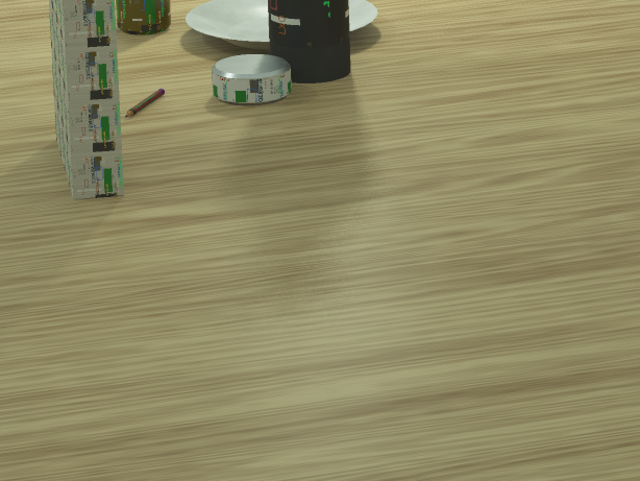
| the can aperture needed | 0.08 m. |
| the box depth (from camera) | 3.57 m. |
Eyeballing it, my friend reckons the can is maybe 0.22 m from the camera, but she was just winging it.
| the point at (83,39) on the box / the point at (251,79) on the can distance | 0.36 m. |
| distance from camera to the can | 3.88 m. |
